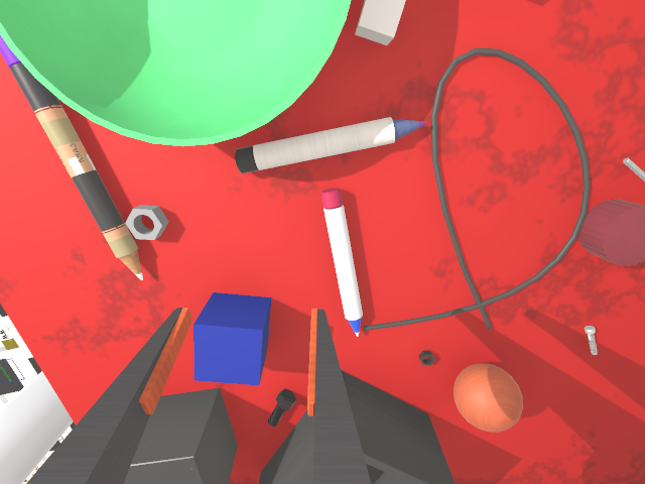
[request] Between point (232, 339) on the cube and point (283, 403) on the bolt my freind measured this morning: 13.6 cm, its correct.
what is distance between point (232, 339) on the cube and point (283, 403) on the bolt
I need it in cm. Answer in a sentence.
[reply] I get 13.6 cm.
